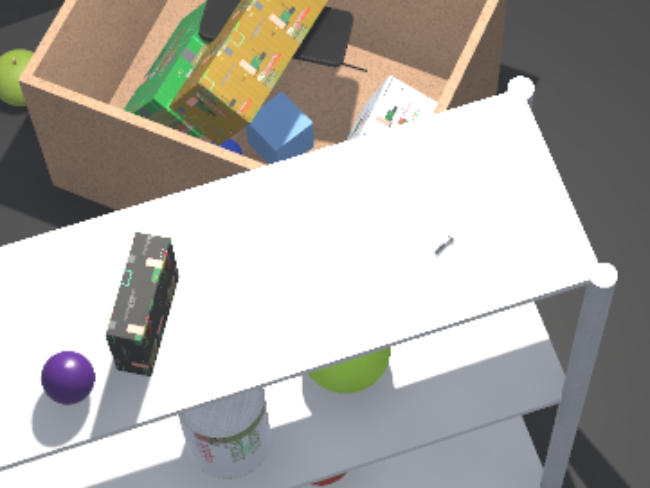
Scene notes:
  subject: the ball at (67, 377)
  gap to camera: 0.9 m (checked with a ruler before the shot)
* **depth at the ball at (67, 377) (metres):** 0.9
